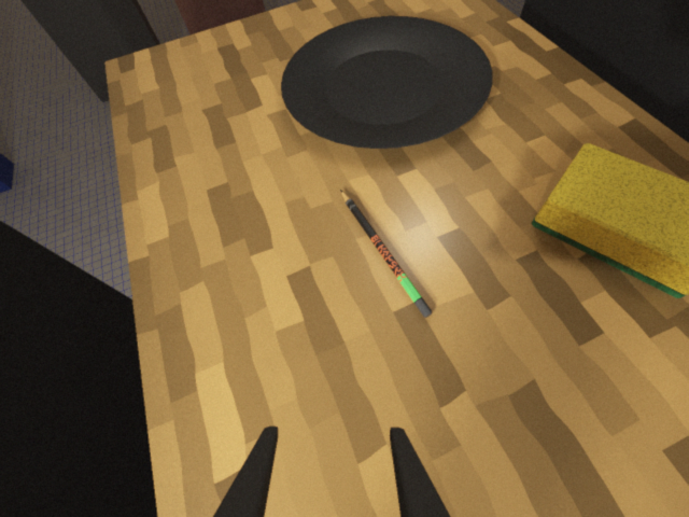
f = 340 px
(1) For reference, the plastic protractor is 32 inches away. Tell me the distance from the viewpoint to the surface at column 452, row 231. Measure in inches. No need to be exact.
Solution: about 11 inches
